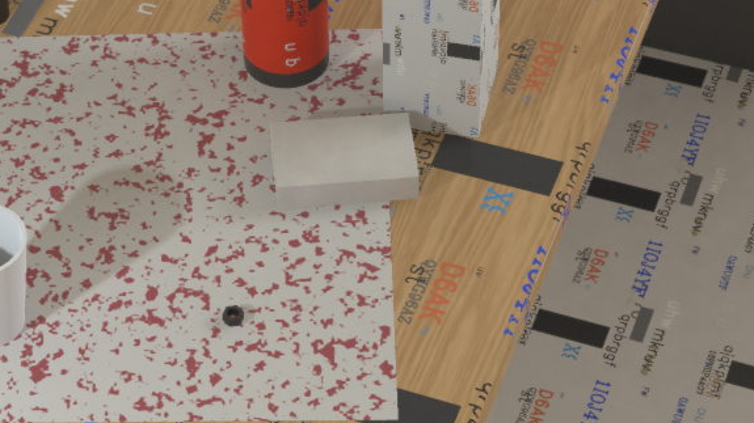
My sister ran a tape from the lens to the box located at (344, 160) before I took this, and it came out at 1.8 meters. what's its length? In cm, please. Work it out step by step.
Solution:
Depth ≈ 180.0 cm (your figure)
Opposite edges: (273, 166), (415, 155)
Size in pixels = √((415 − 273)² + (166 − 155)²) = 142 px
Focal length ≈ 2560 px
Real size = depth × size in pixels ÷ focal length = 180.0 × 142 ÷ 2560 = 10.0 cm
